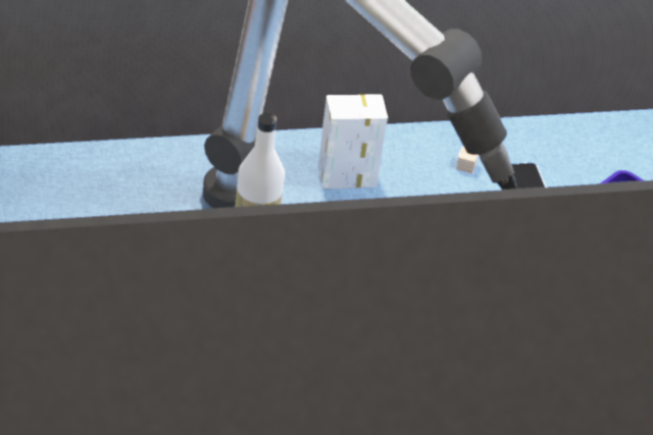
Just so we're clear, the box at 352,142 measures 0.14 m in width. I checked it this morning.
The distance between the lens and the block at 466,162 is 5.5 m.
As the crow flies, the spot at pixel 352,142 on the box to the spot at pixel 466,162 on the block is 0.31 m.
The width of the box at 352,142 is 0.14 m.
